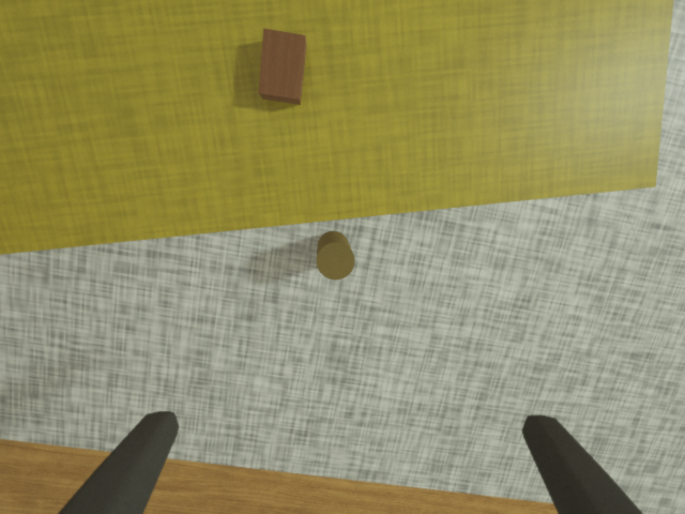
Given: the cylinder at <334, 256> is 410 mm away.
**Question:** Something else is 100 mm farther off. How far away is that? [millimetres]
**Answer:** 510 mm

